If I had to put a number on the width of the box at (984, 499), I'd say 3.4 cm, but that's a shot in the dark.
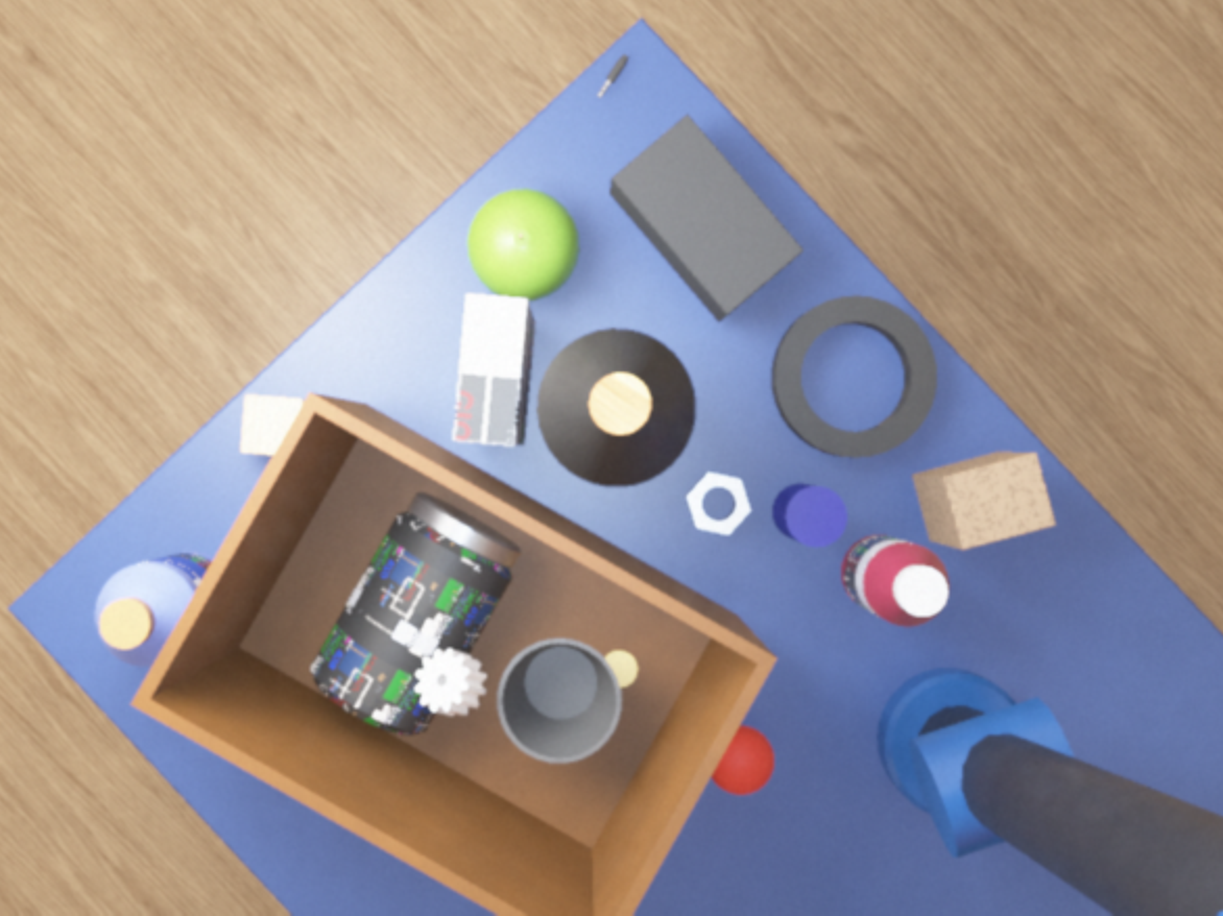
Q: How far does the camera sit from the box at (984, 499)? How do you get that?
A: Actual size ≈ 5.3 cm
Endpoints: (973, 460), (994, 541)
Size in pixels = √((994 − 973)² + (541 − 460)²) = 84 px
Focal length ≈ 1500 px
Distance = focal length × actual size ÷ size in pixels = 1500 × 5.3 ÷ 84 = 94.6 cm
